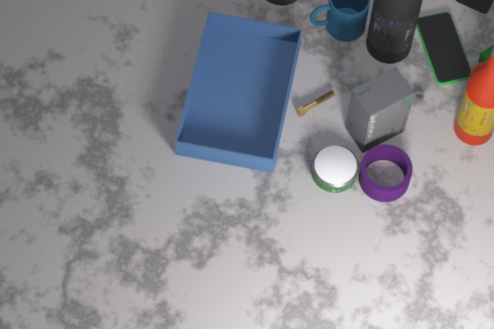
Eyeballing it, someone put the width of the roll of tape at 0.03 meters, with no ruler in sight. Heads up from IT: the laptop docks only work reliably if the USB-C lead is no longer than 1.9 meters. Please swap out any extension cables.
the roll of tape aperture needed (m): 0.09
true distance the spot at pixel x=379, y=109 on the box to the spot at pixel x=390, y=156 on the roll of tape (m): 0.14
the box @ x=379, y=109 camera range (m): 2.5
